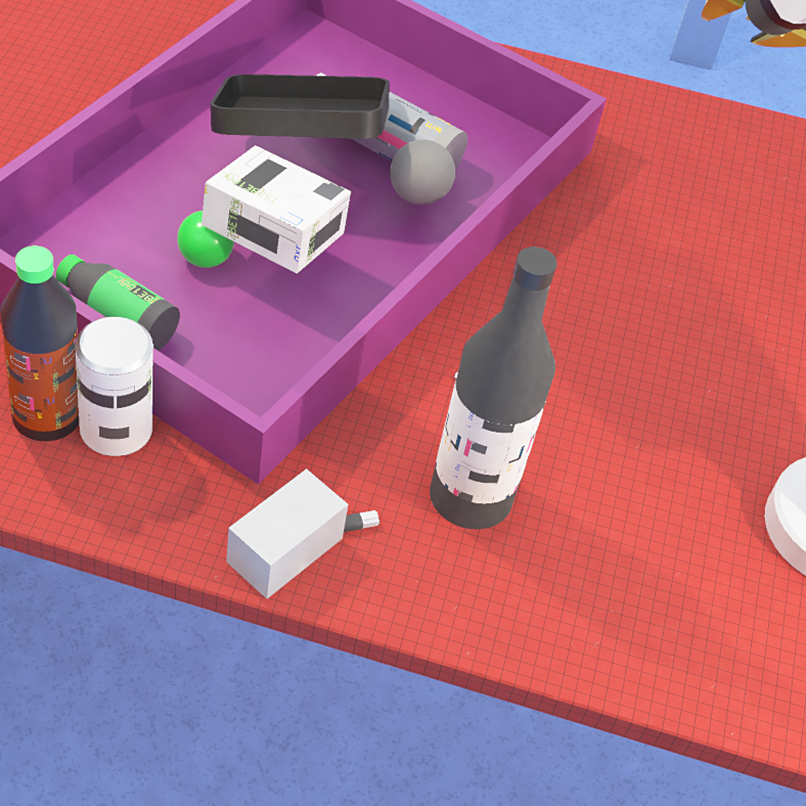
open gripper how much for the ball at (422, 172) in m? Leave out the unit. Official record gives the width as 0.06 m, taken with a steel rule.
0.06
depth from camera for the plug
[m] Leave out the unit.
1.23
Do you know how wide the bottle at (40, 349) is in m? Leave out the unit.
0.05
